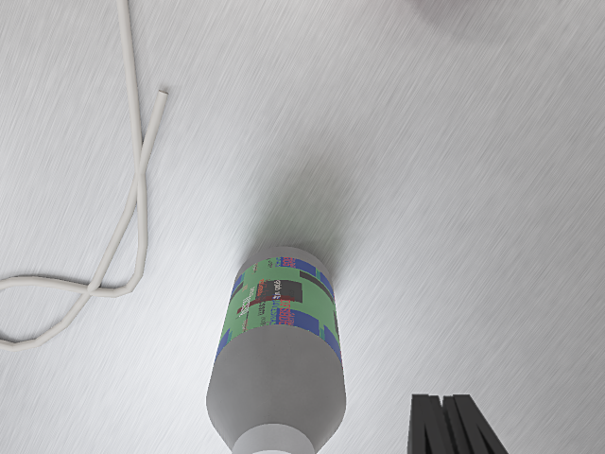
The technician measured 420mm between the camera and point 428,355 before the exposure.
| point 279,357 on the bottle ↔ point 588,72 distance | 259mm. |
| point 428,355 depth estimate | 420mm. |
